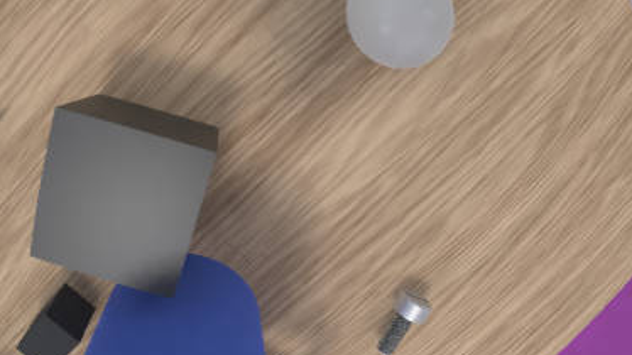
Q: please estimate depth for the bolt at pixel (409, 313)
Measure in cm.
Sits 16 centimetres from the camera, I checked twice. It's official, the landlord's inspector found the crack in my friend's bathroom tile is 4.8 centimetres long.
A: 16 centimetres
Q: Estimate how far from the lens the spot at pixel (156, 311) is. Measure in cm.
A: around 11 centimetres
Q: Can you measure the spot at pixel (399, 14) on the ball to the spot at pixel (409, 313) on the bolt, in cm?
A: around 10 centimetres
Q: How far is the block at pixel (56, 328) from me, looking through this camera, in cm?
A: around 13 centimetres
